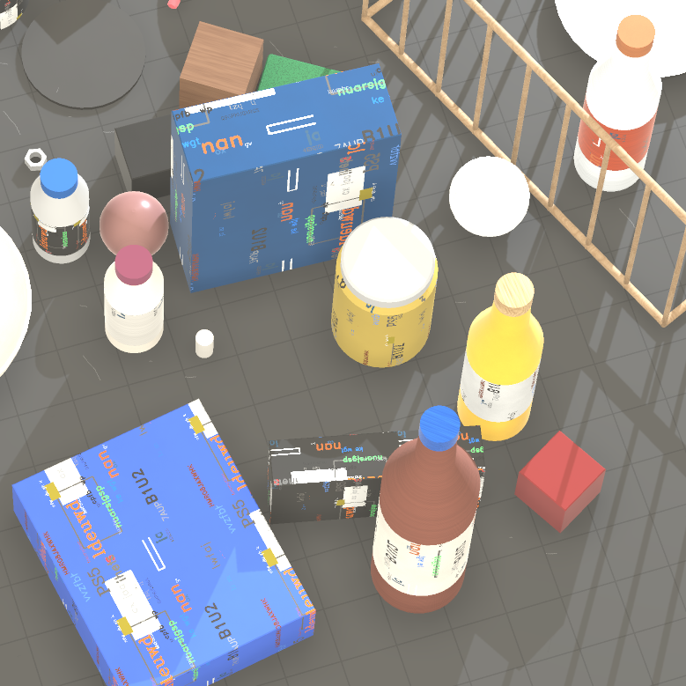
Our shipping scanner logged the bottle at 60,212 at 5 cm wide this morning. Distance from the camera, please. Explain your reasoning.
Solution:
Physical size ~ 5.0 cm (given)
Endpoints: (31, 212), (89, 209)
Size in pixels = sqrt((89 - 31)**2 + (212 - 209)**2) = 58 px
Focal length ~ 4520 px
Depth = focal length * physical size / size in pixels = 4520 * 5.0 / 58 = 389.7 cm
